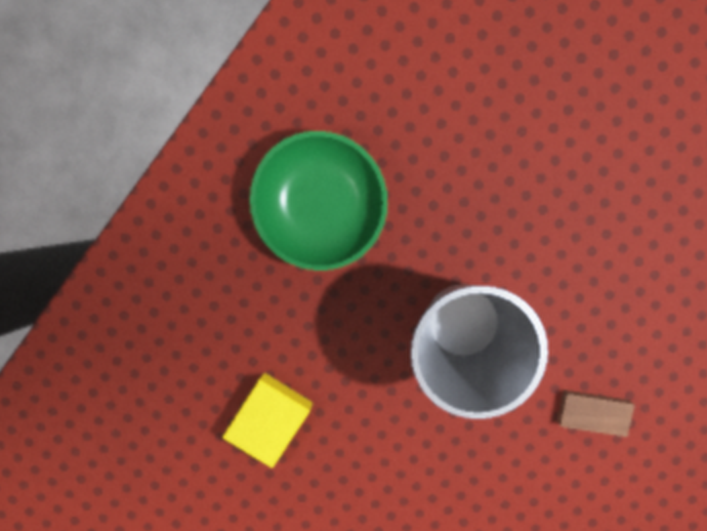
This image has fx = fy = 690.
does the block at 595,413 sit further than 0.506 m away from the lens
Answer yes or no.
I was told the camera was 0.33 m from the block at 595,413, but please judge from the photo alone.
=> No
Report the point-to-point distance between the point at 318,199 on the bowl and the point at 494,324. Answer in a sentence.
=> The segment joining the point at 318,199 on the bowl and the point at 494,324 has a length of 0.139 m.
